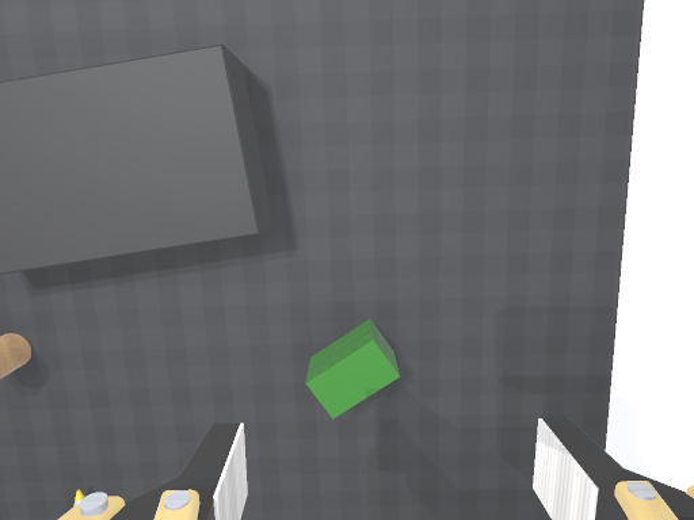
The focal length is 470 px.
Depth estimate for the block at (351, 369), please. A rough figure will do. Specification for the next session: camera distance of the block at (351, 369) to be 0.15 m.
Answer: 0.23 m from the camera.
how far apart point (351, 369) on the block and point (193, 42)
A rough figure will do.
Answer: Roughly 0.18 m in a straight line.
